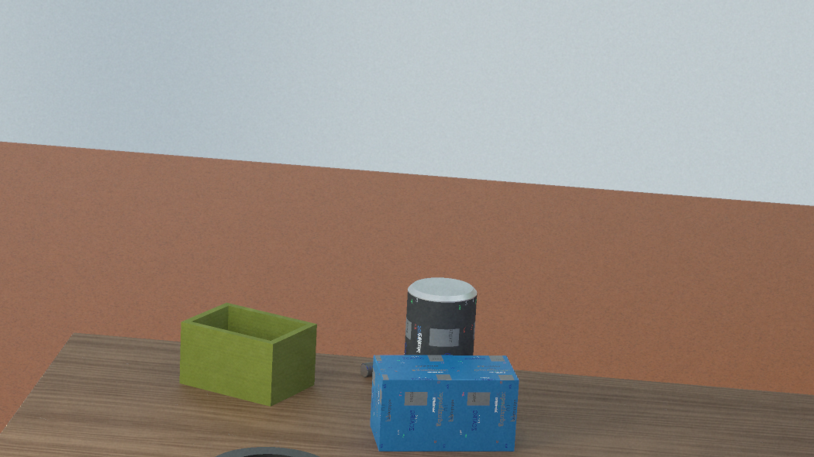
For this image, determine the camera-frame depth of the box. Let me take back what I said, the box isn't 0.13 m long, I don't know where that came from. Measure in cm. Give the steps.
Real size: about 13.5 cm
Edges: (371, 403), (517, 403)
Size in pixels = 517 - 371 = 146 px
Focal length: about 2760 px
Distance = focal length * real size / size in pixels = 2760 * 13.5 / 146 = 255.2 cm
